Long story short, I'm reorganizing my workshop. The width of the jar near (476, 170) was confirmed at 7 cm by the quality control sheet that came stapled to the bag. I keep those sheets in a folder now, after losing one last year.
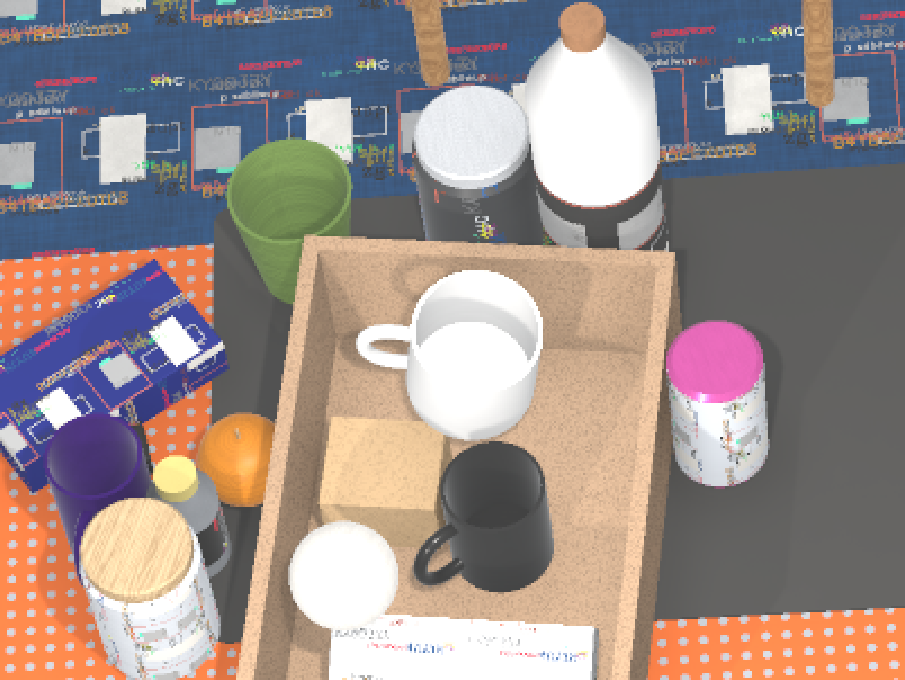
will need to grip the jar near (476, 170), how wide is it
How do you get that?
Real span = 7.0 cm (your figure)
So the width is 7.0 cm.
